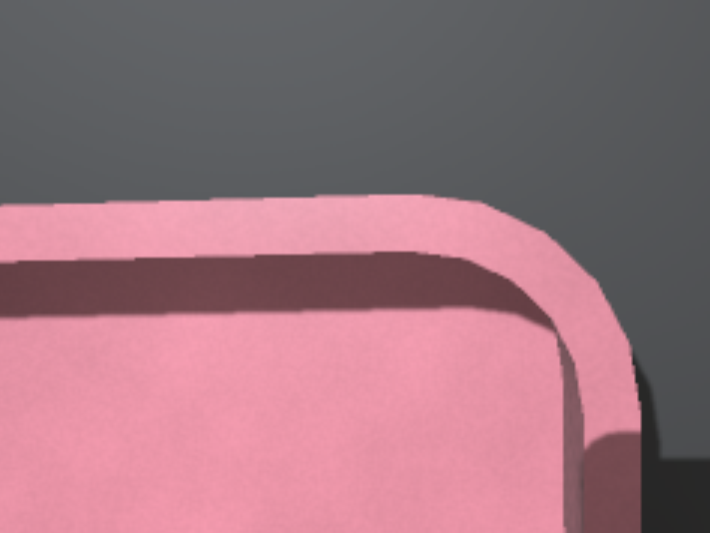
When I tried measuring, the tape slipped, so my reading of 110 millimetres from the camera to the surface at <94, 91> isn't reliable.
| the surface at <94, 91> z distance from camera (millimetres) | 146 |
